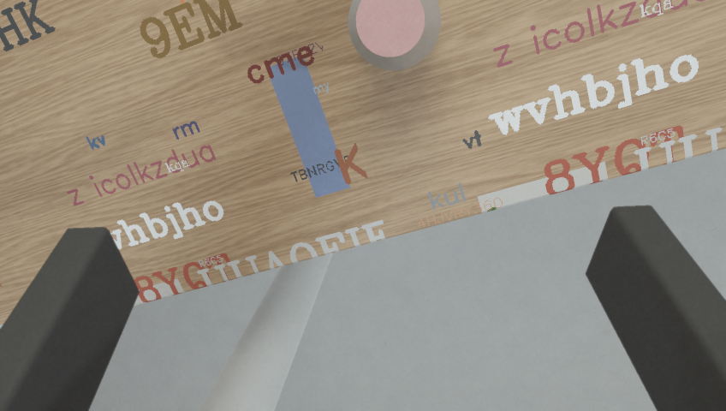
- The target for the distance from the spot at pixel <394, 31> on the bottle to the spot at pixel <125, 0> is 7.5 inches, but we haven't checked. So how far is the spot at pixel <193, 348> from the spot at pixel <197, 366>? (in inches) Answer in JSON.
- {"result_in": 2.6}
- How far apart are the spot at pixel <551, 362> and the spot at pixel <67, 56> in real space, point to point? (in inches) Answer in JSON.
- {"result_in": 52.1}
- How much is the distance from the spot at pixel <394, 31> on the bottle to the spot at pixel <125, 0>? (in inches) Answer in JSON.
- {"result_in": 9.4}
